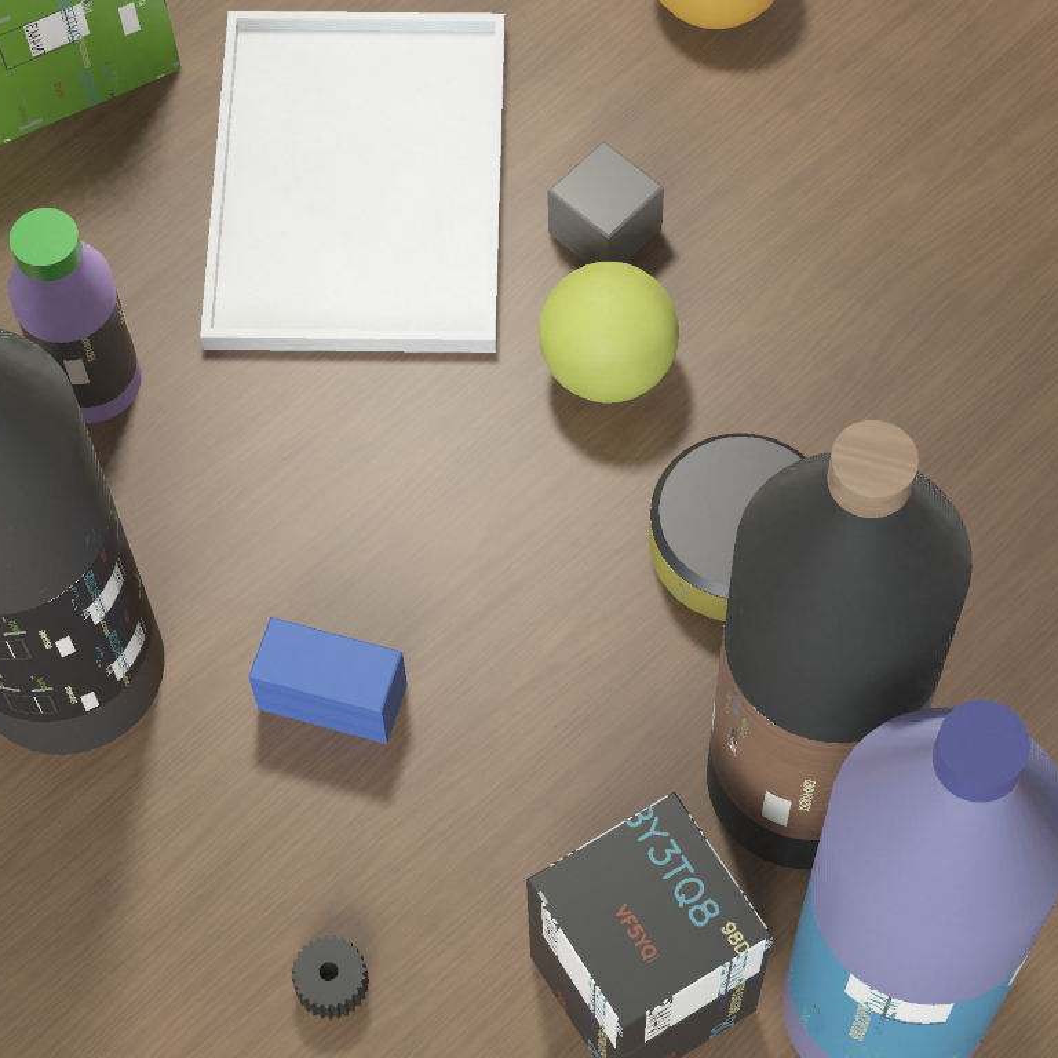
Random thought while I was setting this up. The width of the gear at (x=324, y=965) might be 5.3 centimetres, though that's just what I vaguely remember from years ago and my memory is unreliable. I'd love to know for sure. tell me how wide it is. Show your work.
Depth ~ 111.7 cm
Endpoints: (294, 986), (366, 968)
Apparent span = sqrt((366 - 294)**2 + (986 - 968)**2) = 74 px
Focal length ~ 2620 px
Real span = depth * apparent span / focal length = 111.7 * 74 / 2620 = 3.2 cm
